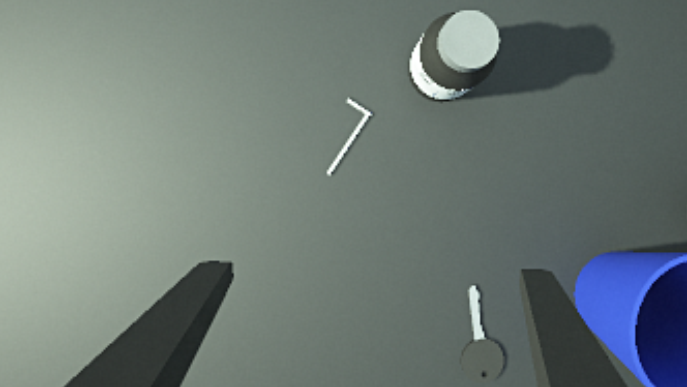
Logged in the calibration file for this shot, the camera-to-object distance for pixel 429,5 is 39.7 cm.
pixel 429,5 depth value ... 39.7 cm
